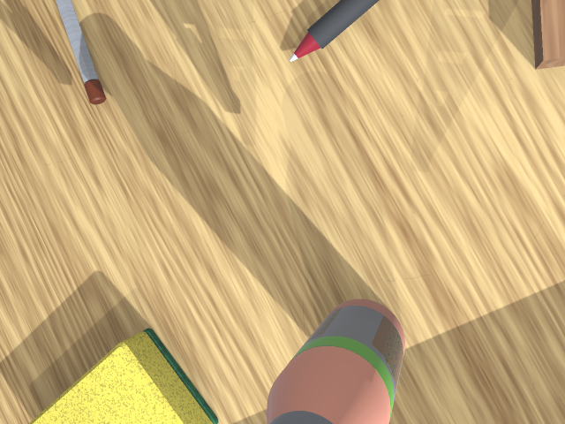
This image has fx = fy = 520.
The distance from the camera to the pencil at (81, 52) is 307 millimeters.
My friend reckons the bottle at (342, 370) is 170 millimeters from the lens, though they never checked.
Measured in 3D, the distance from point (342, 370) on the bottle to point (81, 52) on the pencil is 240 millimeters.
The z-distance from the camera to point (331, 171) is 277 millimeters.
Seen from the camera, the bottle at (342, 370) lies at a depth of 182 millimeters.
